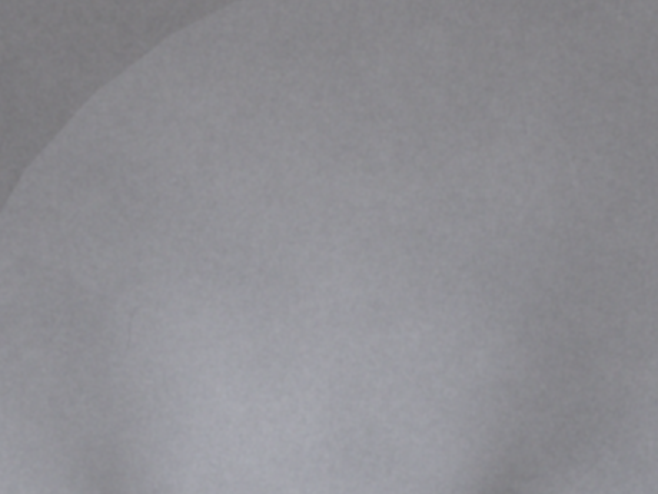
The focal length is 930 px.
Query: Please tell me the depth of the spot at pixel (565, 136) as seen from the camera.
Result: 12.1 cm
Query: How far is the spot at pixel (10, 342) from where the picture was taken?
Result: 13.1 cm
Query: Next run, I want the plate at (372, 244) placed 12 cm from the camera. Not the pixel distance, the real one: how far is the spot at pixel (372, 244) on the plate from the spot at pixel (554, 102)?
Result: 3 cm
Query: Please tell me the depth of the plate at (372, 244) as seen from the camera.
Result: 12.5 cm
